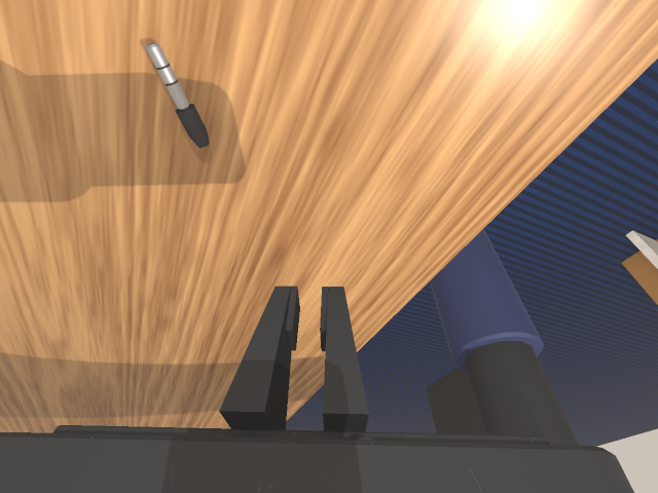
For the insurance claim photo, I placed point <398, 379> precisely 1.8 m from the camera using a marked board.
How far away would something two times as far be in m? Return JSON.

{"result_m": 3.6}

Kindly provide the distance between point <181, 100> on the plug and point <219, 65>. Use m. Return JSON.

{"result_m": 0.02}

